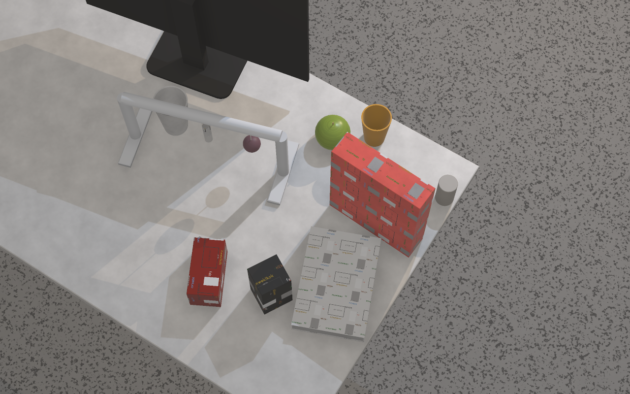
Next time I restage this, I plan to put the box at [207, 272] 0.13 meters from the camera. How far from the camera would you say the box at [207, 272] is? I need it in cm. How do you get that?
True size ≈ 14.4 cm
Edges: (203, 305), (211, 239)
Apparent size = √((211 - 203)² + (305 - 239)²) = 66 px
Focal length ≈ 1040 px
Distance = focal length × true size / apparent size = 1040 × 14.4 / 66 = 226.9 cm
